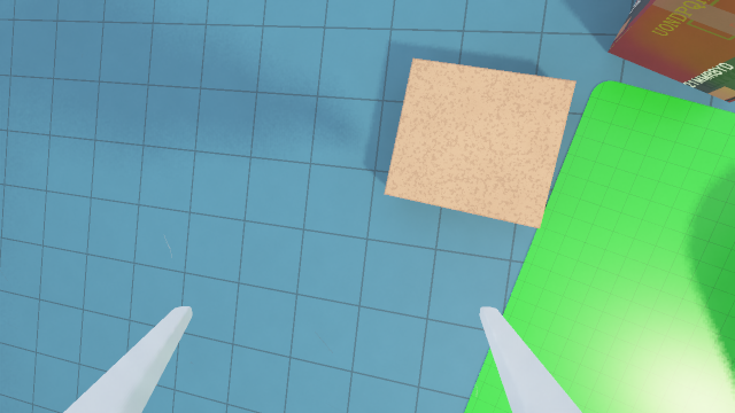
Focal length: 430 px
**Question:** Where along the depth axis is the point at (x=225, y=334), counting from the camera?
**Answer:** 305 mm

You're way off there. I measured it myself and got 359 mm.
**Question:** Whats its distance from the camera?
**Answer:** 359 mm

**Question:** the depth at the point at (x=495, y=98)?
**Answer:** 262 mm

